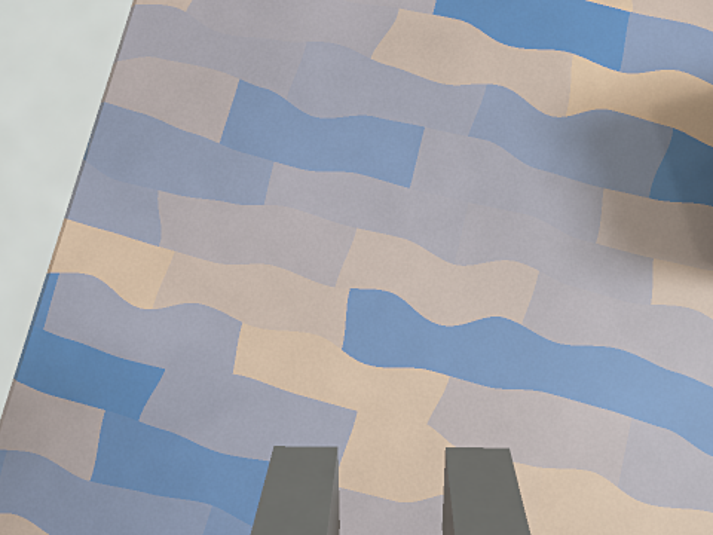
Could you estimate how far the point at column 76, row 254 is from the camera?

Looks like 192 mm.

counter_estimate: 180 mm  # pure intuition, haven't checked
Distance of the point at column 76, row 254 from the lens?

Depth: 192 mm.

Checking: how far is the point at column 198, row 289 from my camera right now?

Depth: 189 mm.

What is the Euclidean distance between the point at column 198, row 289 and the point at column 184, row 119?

46 mm

